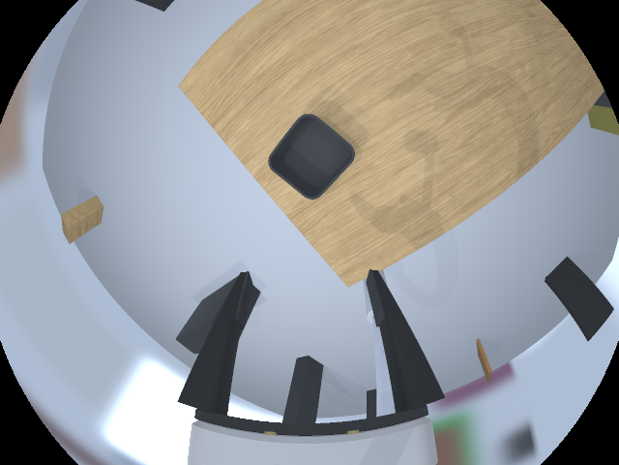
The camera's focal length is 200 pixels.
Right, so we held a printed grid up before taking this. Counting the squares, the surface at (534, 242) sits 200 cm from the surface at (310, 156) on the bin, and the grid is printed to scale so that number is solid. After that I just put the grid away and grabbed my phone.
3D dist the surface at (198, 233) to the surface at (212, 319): 63.8 cm
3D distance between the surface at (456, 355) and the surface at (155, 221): 350 cm
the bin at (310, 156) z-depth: 43 cm
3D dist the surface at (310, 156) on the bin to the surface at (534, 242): 200 cm
